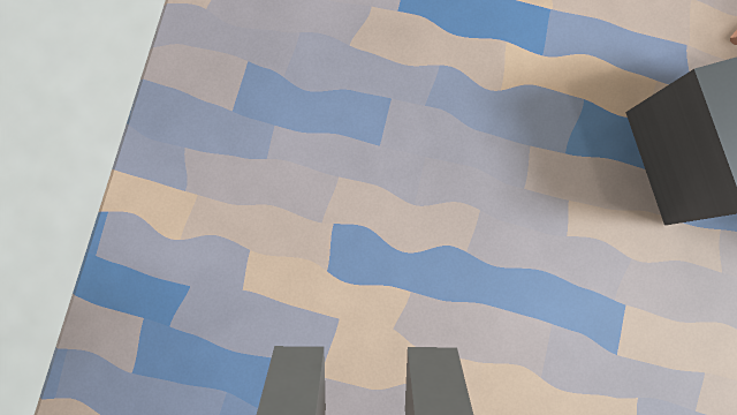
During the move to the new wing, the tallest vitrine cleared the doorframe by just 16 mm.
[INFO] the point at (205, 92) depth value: 192 mm
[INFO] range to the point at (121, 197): 188 mm
